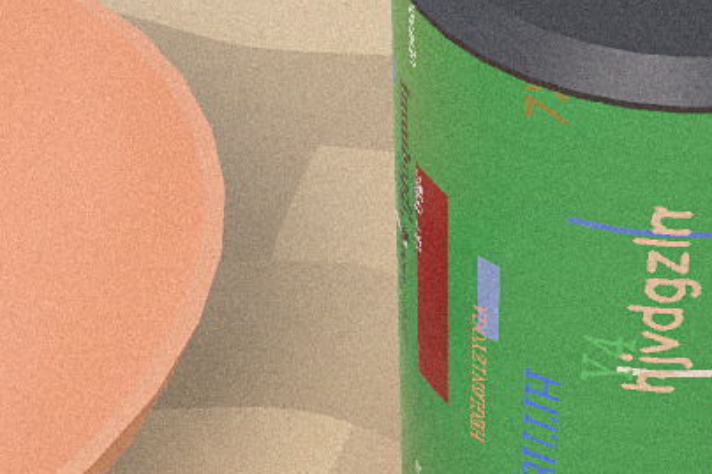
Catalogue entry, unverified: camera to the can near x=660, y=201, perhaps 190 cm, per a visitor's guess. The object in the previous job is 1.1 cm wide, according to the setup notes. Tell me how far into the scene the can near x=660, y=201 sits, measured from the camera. 24.2 cm
